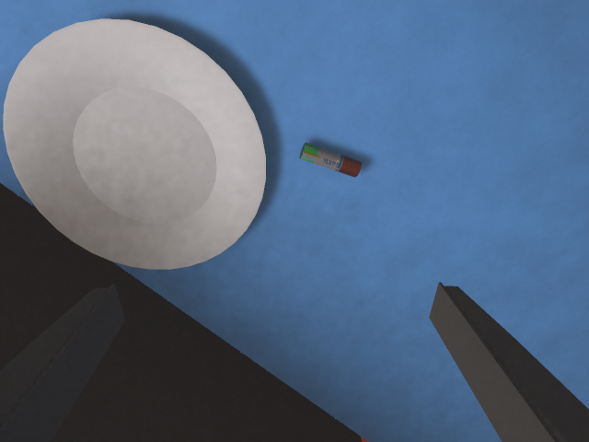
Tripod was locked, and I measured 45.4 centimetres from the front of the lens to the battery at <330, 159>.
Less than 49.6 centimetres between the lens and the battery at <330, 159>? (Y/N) Y
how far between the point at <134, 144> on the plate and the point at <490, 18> around 51 centimetres
